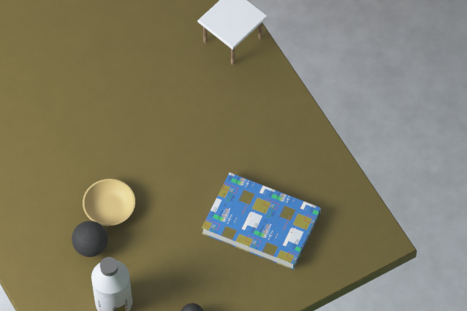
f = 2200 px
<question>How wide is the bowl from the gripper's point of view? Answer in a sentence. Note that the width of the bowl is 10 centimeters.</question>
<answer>The answer is 10 centimeters.</answer>
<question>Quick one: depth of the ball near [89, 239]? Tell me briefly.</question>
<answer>416 centimeters.</answer>
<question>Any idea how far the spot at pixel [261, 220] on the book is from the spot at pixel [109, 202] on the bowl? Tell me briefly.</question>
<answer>30 centimeters</answer>
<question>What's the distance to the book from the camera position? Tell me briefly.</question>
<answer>421 centimeters.</answer>
